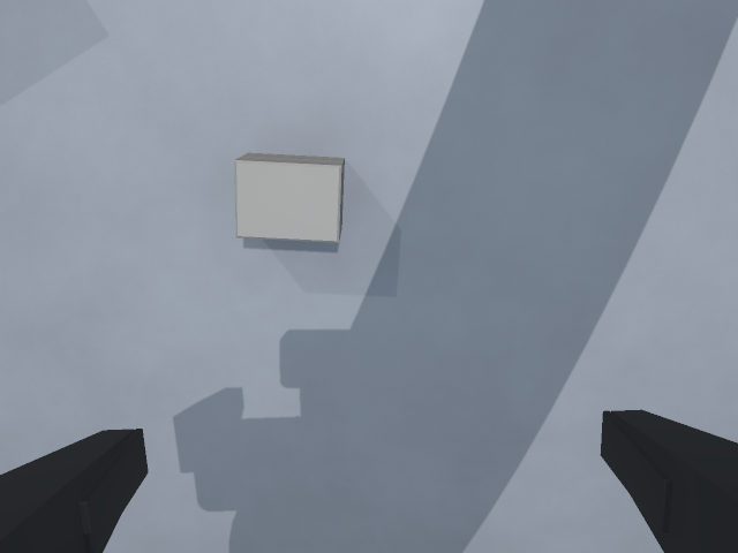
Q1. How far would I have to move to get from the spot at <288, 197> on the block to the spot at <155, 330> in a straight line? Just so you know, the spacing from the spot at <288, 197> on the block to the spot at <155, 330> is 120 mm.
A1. No need to estimate: it's 120 mm.

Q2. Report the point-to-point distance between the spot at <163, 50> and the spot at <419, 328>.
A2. It comes to 193 mm.

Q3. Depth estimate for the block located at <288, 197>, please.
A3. 276 mm.

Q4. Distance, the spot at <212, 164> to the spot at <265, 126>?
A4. 34 mm

